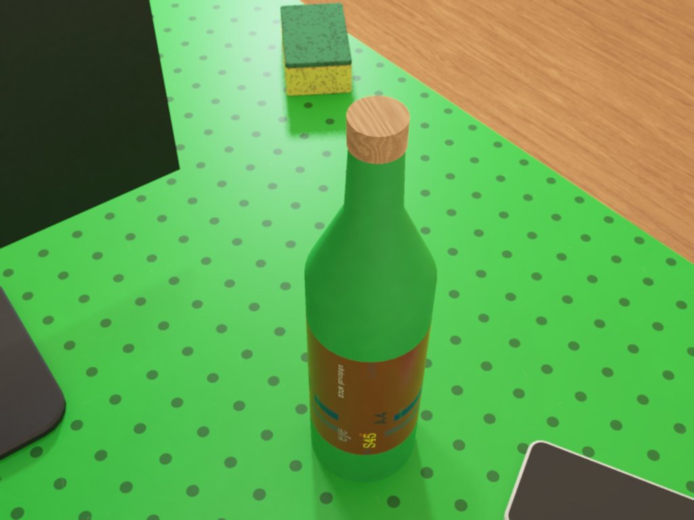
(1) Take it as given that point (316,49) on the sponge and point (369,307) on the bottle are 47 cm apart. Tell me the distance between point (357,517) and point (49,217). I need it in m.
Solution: 0.297 meters
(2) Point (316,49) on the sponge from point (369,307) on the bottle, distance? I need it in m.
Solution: 0.47 meters
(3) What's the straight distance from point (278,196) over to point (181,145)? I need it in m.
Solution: 0.118 meters
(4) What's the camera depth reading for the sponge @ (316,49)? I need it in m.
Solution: 0.884 meters
